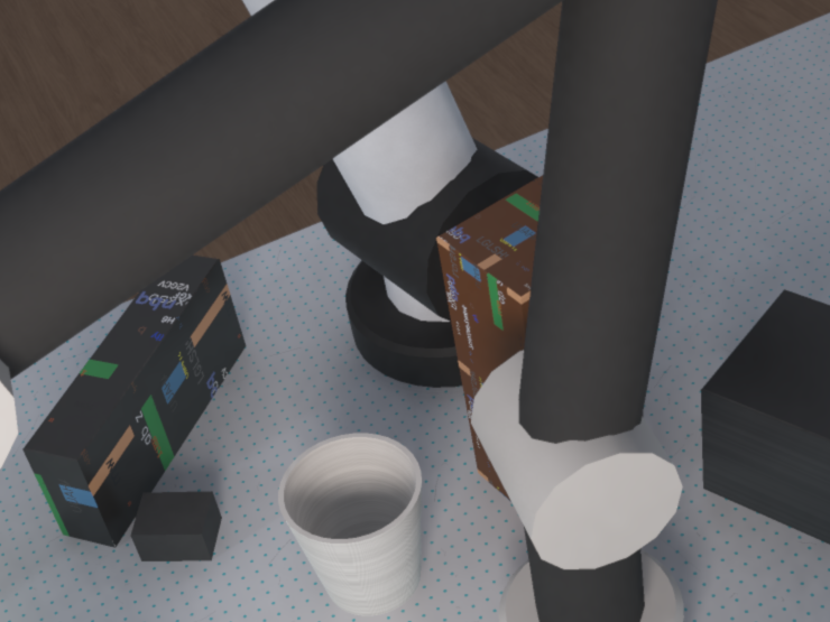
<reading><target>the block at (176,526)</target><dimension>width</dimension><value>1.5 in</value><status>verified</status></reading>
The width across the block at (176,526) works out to 1.5 in.
